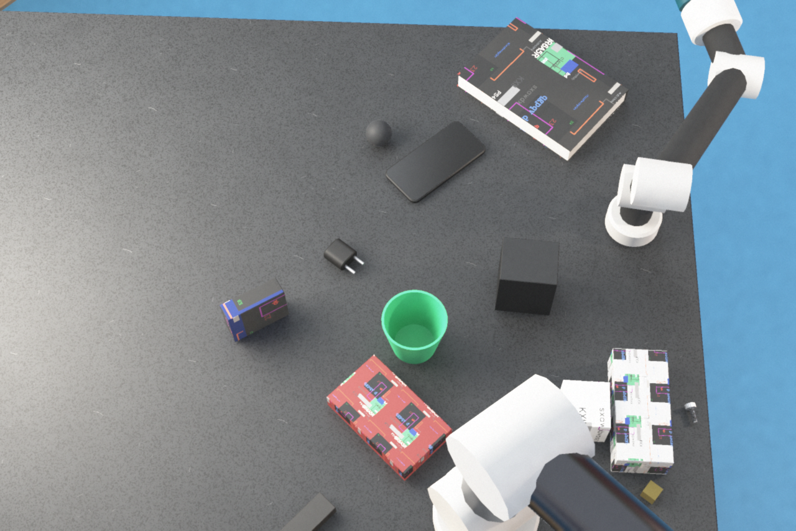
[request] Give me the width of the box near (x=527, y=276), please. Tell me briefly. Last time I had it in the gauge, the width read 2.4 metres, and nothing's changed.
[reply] Roughly 0.08 metres. The 2.4 metres figure must have the wrong number or unit.
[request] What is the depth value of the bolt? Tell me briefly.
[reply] Depth: 1.53 metres.
